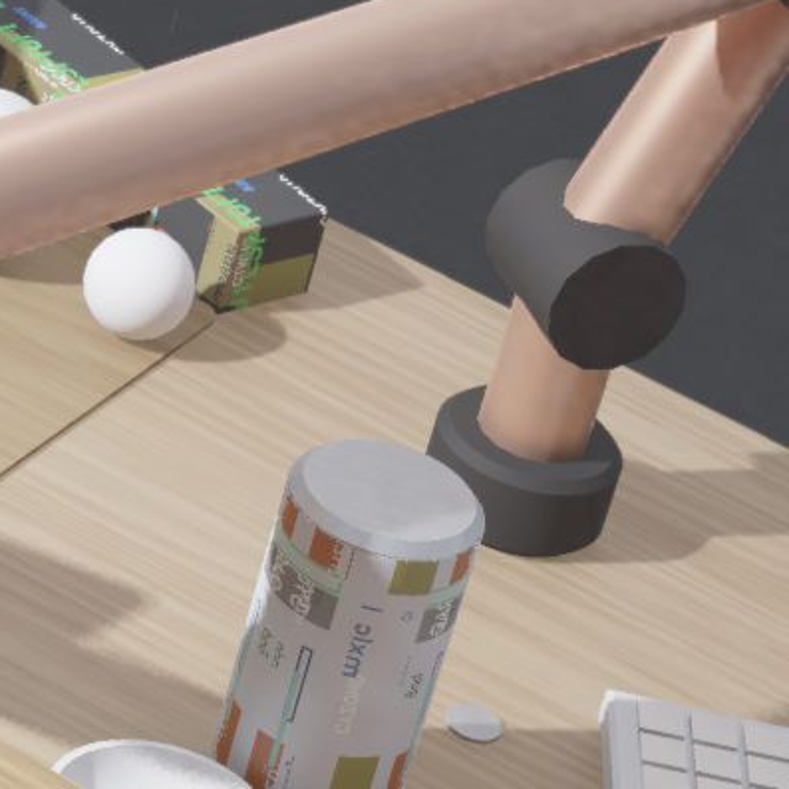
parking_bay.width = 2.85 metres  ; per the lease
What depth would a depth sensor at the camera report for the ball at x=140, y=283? I'd estimate 1.81 metres.
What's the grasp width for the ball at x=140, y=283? Around 0.04 metres, I'd say.
